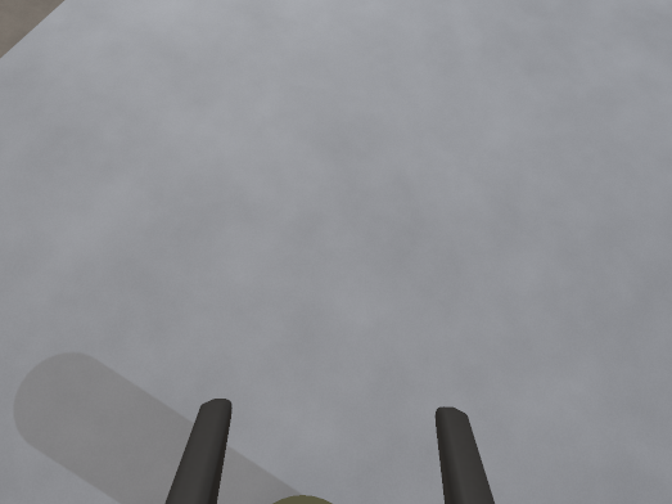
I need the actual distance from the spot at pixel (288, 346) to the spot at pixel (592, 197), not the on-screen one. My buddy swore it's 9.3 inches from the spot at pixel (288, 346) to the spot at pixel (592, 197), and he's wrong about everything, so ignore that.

7.4 inches

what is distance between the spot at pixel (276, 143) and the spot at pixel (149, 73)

3.4 inches

